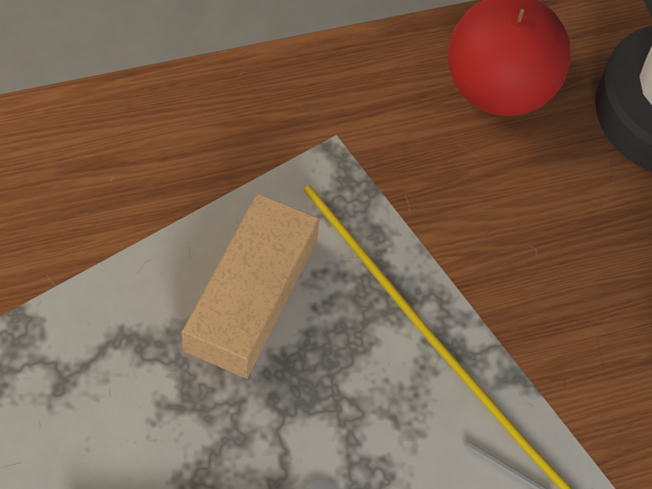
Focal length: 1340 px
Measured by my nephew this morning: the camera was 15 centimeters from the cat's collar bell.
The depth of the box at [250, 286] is 81.1 centimeters.
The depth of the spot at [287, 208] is 83.8 centimeters.
